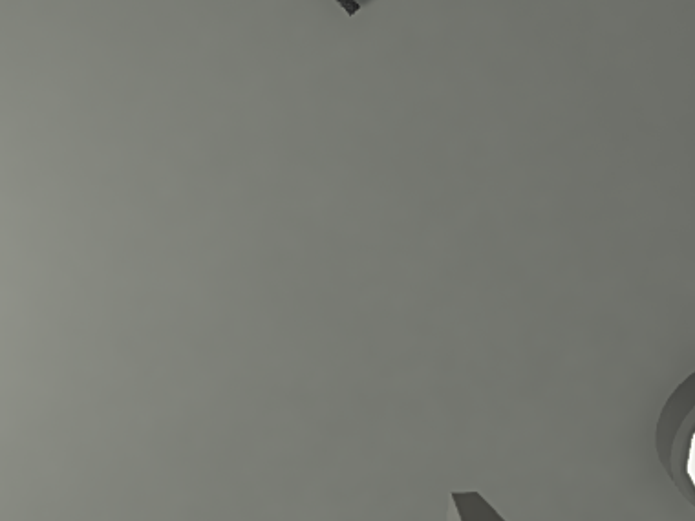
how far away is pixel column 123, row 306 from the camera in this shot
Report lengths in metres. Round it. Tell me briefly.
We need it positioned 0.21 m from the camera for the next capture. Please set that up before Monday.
0.38 m, roughly.
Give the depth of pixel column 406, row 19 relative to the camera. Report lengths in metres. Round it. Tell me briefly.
Maybe 0.33 m.
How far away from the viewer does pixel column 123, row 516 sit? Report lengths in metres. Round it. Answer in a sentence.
I'd say 0.43 m.
